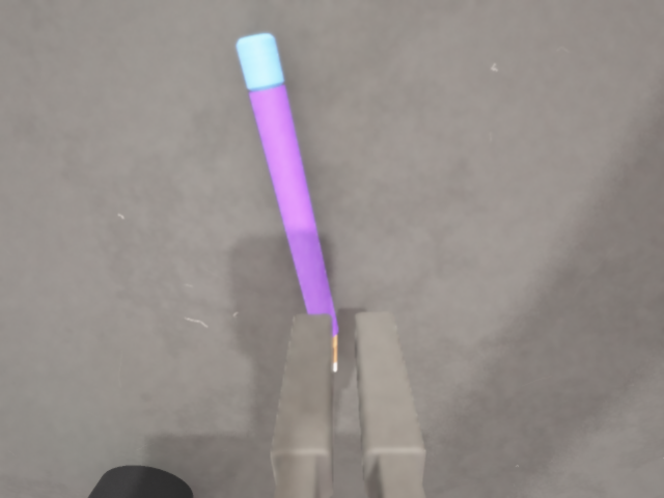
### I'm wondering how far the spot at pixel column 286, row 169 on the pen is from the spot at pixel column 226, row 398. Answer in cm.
11.1 cm

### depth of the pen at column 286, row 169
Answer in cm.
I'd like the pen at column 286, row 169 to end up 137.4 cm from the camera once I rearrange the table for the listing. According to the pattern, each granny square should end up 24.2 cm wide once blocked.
9.4 cm

